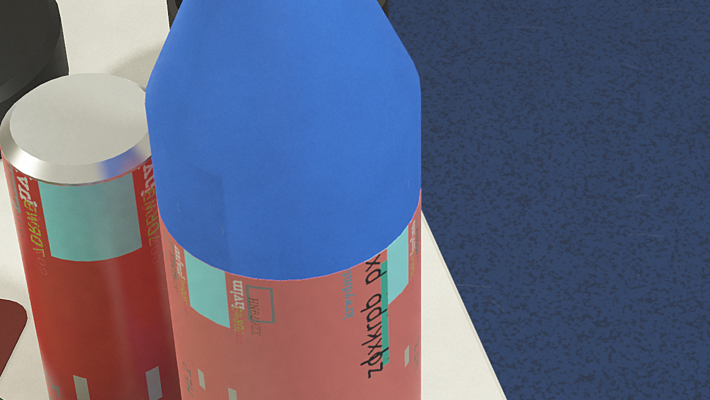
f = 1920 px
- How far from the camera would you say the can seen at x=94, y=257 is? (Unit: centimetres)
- 60.9 cm
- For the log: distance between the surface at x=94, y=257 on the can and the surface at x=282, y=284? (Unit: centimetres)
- 10.3 cm
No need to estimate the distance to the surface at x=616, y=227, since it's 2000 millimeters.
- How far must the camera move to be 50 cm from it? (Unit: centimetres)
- 150 cm
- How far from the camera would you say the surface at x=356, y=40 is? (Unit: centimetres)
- 49.1 cm
